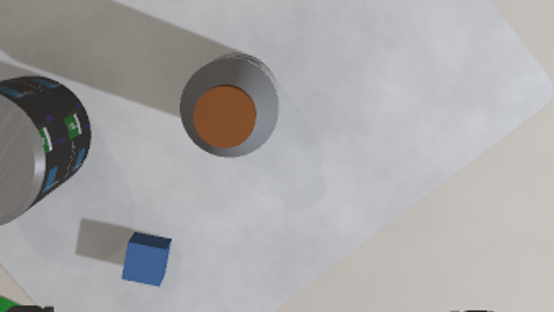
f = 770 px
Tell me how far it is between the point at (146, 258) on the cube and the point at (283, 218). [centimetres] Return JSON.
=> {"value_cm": 9}
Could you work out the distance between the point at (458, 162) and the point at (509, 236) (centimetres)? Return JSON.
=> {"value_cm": 6}
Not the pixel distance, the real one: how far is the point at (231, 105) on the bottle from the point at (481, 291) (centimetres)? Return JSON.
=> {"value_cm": 24}
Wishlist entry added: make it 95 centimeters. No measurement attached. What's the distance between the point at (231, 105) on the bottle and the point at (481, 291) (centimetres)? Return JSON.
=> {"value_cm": 24}
